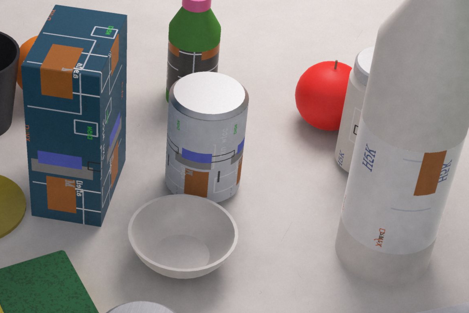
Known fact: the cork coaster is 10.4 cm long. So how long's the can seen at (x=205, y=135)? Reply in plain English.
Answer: That's around 11.8 cm.
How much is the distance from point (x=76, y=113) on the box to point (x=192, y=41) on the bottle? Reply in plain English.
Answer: 21 cm
